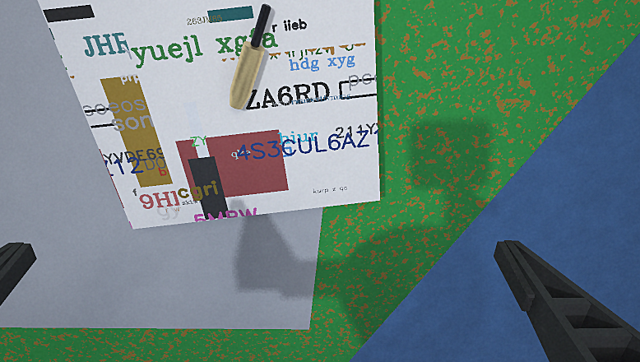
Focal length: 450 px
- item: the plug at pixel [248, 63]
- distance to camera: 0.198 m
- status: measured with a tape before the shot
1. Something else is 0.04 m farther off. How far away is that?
0.238 m
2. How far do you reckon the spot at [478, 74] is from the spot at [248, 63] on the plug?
~0.128 m
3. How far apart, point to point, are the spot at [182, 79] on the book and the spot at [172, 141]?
~0.033 m
